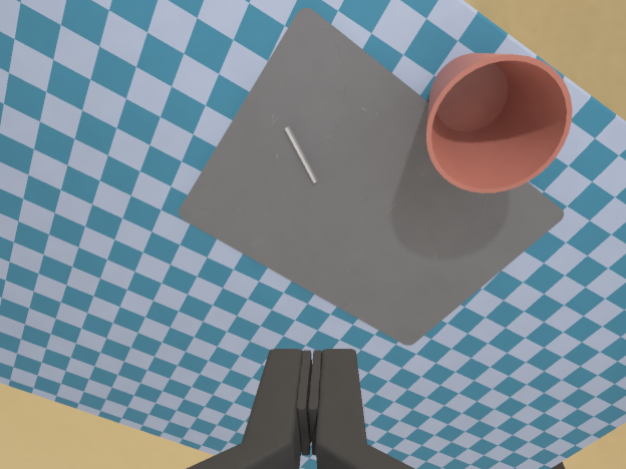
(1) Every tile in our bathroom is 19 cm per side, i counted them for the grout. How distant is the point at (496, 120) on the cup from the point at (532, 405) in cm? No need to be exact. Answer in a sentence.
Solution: I'd say 36 cm.
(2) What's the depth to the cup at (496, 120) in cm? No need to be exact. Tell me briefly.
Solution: Maybe 31 cm.
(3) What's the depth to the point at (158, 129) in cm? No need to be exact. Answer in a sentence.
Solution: It's about 35 cm away.
